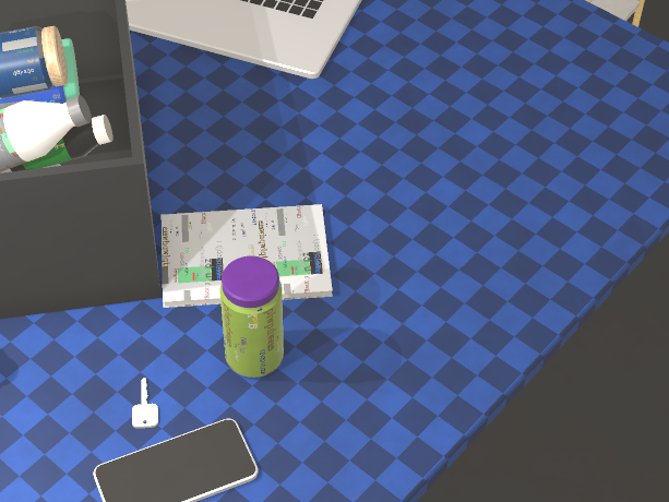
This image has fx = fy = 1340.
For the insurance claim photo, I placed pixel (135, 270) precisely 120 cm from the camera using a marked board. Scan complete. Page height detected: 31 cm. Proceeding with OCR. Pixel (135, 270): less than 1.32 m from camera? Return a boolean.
true
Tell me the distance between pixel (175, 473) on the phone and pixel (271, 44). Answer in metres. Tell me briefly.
Straight-line distance, pixel (175, 473) on the phone to pixel (271, 44): 0.53 m.
